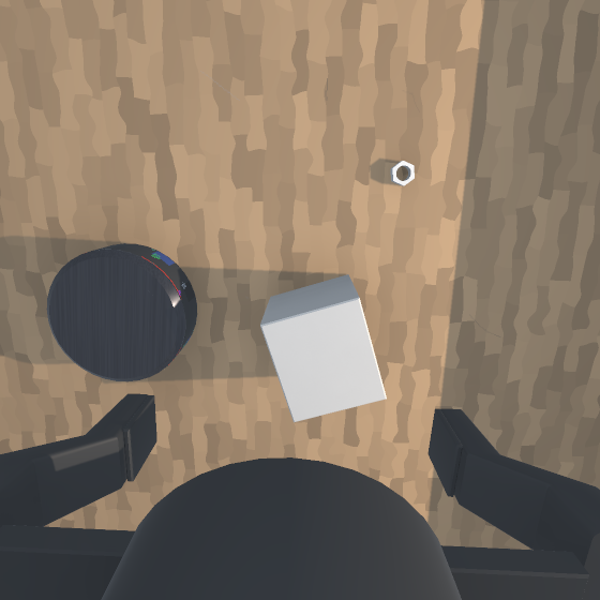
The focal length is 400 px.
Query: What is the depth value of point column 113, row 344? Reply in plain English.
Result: Point column 113, row 344 has a depth from the camera of 242 mm.
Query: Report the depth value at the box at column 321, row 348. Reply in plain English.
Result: The camera depth at the box at column 321, row 348 is 212 mm.
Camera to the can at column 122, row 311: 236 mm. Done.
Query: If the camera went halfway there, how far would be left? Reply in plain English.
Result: It works out to 118 mm.
